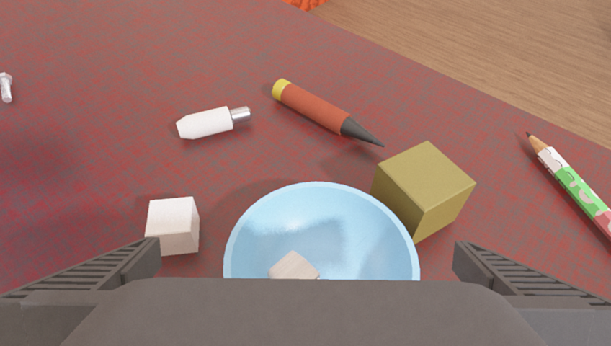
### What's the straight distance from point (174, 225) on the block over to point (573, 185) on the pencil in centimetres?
About 21.7 centimetres

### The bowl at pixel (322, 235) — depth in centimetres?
About 19.1 centimetres

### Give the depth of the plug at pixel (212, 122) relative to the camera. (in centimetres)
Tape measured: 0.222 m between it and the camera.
22.2 centimetres

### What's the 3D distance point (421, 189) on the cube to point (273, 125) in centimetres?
About 10.9 centimetres

